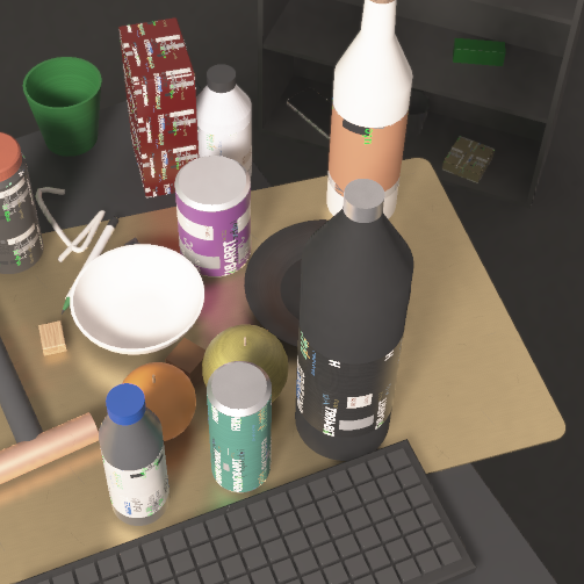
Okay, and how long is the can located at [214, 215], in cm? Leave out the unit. 12.5
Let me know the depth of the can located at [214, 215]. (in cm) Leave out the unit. 110.8
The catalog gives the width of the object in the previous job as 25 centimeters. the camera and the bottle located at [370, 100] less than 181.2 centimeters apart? yes
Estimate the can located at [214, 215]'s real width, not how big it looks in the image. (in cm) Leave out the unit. 7
